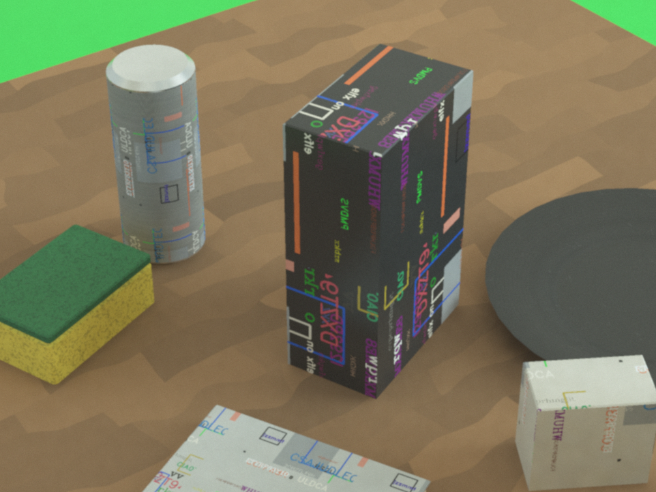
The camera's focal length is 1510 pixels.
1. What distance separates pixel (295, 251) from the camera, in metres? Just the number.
0.829
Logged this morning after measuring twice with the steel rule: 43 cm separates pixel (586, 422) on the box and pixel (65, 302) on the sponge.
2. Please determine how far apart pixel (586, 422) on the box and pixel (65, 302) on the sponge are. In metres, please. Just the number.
0.43
